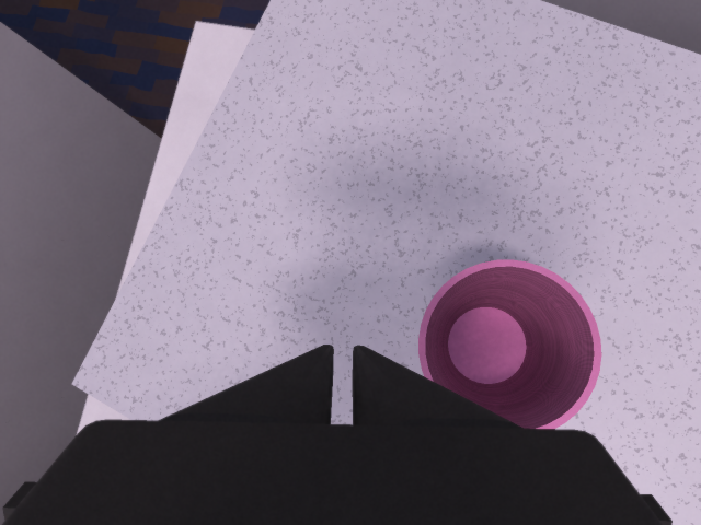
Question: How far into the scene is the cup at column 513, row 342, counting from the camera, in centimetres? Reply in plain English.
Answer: 33.6 centimeters, roughly.

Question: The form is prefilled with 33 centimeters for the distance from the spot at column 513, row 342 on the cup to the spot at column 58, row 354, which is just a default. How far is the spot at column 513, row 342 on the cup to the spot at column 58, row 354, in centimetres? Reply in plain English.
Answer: Straight line: 62.9 centimeters.

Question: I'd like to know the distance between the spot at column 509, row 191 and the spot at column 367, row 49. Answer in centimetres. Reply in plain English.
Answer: Just about 14.1 centimeters.

